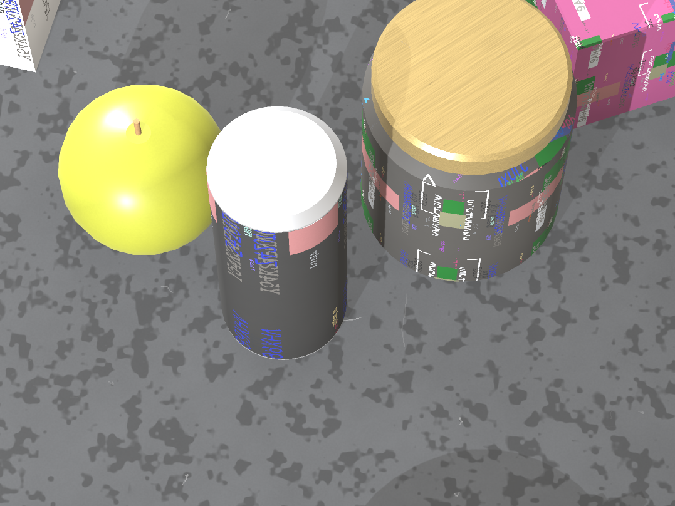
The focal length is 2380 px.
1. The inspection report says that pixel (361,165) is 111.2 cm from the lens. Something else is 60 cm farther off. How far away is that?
171.2 cm
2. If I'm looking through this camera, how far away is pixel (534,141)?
102.7 cm
